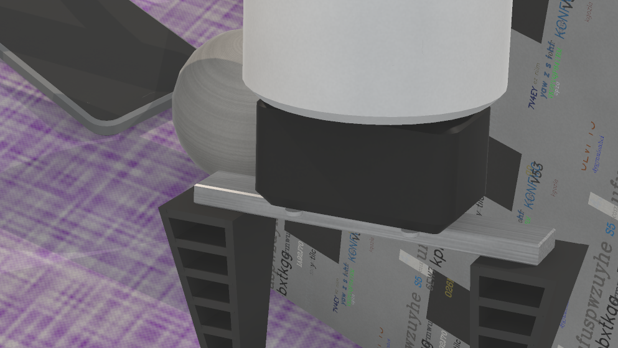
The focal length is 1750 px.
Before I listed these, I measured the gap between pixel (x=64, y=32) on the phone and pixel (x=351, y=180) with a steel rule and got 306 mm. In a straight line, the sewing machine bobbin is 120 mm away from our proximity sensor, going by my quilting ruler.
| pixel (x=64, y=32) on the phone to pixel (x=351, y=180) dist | 306 mm |
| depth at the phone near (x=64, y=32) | 659 mm |
